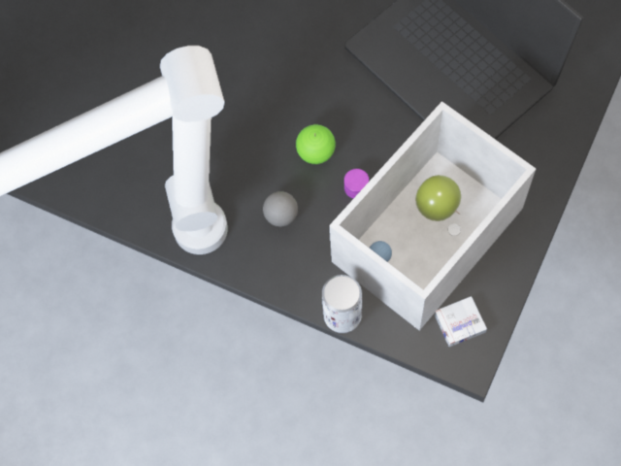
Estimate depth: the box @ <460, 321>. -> Maybe 1.99 metres.
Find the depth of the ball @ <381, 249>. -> Approximately 2.02 metres.
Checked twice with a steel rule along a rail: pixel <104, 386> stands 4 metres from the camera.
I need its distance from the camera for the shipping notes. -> According to the information above, 4 metres.
